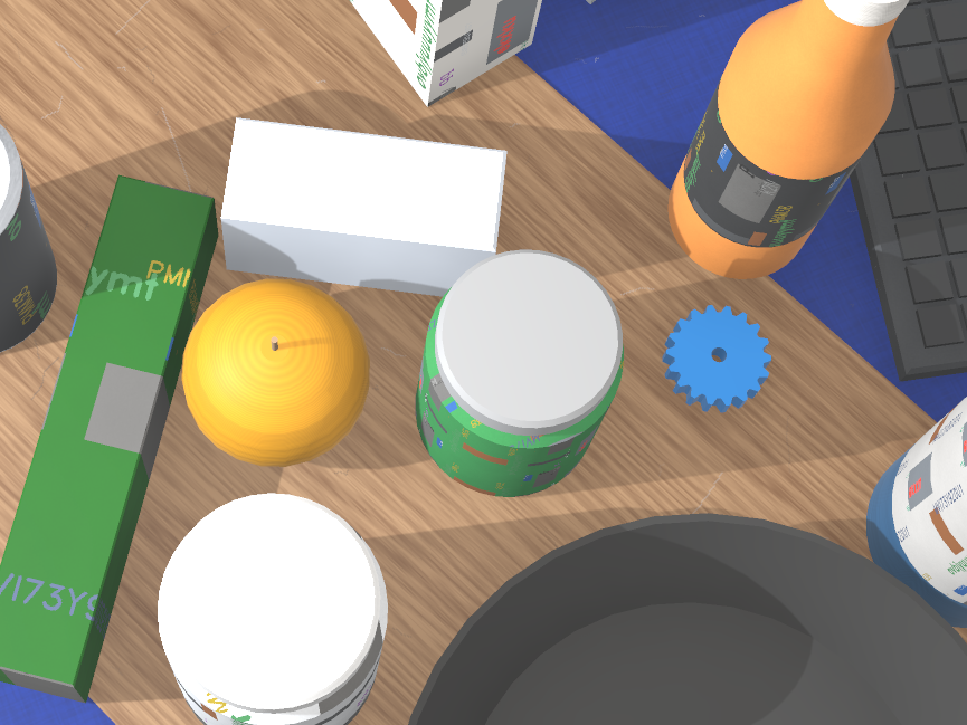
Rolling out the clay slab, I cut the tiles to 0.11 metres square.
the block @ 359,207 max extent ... 0.107 metres
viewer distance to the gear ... 0.86 metres
